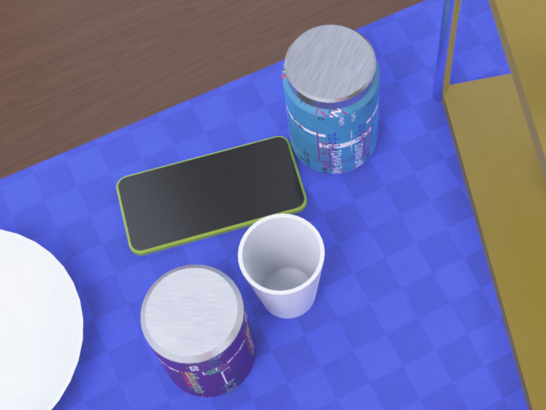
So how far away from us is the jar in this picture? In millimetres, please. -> Approximately 820 mm.
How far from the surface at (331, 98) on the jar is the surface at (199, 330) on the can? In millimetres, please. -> Roughly 201 mm in a straight line.
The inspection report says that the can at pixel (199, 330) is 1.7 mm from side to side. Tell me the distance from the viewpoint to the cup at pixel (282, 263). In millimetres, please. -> I'd estimate 885 mm.
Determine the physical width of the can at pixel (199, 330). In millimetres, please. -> Roughly 70 mm. The 1.7 mm figure must have the wrong number or unit.
